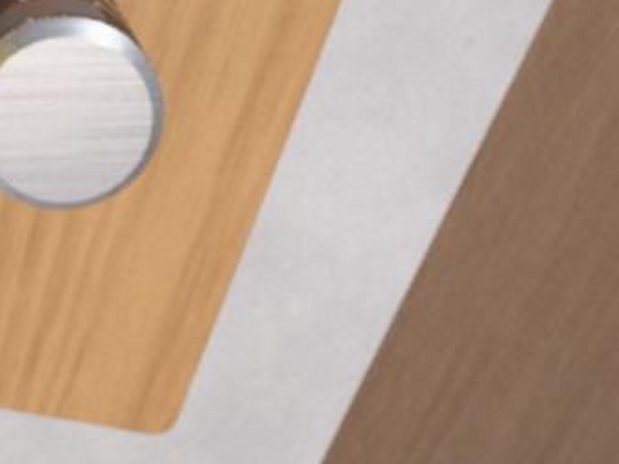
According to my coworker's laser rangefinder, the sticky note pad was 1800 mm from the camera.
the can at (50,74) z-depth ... 274 mm
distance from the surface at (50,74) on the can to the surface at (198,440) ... 266 mm
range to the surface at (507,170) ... 1558 mm
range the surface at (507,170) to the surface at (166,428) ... 1125 mm
